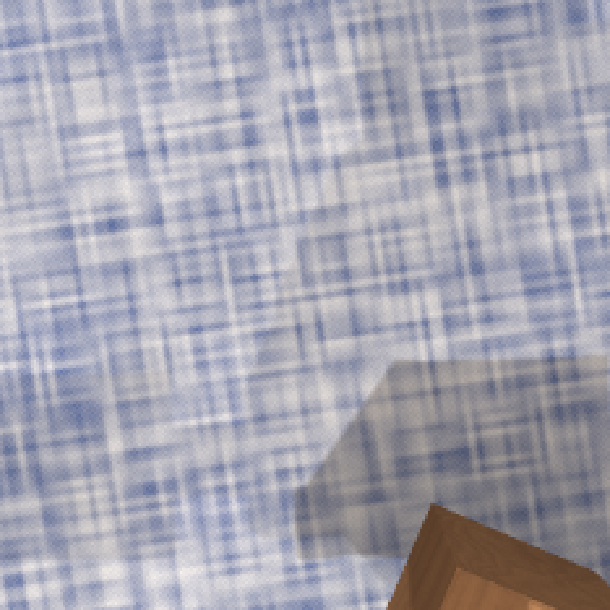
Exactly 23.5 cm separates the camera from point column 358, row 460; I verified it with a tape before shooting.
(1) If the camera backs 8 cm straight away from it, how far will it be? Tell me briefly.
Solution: It works out to 31.5 cm.
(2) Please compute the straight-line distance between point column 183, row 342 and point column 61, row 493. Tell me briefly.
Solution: Straight line: 4.6 cm.
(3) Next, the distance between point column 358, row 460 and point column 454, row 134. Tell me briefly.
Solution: 8 cm
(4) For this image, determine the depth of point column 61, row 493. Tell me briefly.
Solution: The depth is 23.8 cm.
